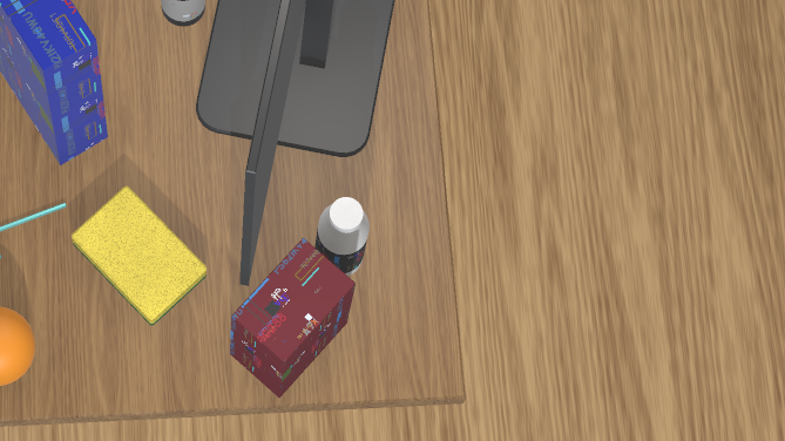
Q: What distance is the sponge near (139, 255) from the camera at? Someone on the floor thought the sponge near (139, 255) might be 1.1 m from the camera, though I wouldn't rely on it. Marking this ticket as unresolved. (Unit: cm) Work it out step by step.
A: Real size ≈ 7.4 cm
Edges: (110, 282), (167, 227)
Size in the image = √((167 - 110)² + (282 - 227)²) = 79 px
Focal length ≈ 2580 px
Depth = focal length · real size / size in the image = 2580 · 7.4 / 79 = 241.7 cm
